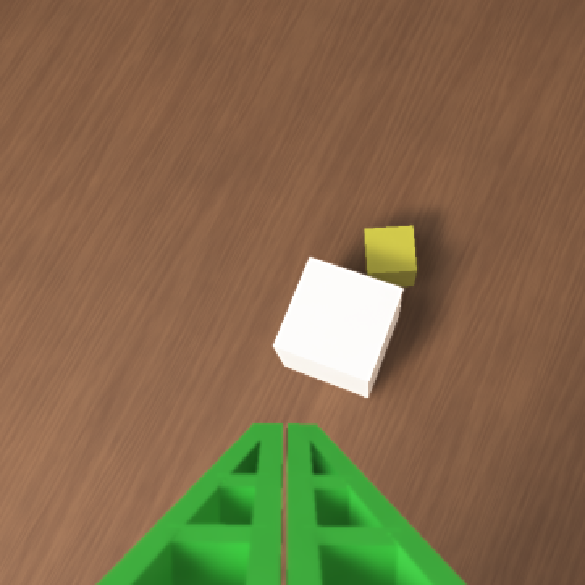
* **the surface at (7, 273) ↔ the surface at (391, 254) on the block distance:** 26.1 centimetres
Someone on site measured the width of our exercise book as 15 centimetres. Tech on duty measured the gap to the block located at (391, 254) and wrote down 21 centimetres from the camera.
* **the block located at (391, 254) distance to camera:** 21 centimetres
